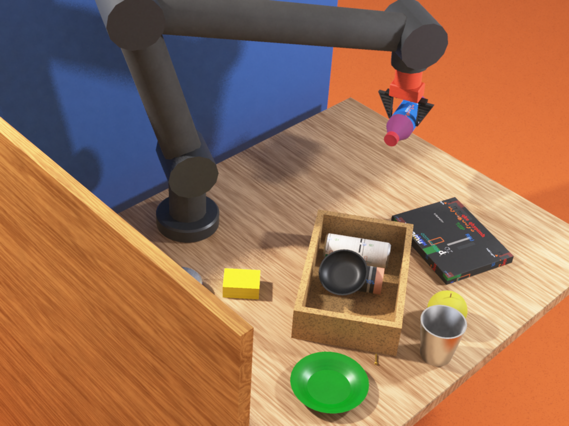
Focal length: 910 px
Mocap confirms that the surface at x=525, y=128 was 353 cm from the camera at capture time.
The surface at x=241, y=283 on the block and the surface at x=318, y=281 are 16 cm apart.
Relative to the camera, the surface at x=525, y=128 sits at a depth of 353 cm.
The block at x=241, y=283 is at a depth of 178 cm.
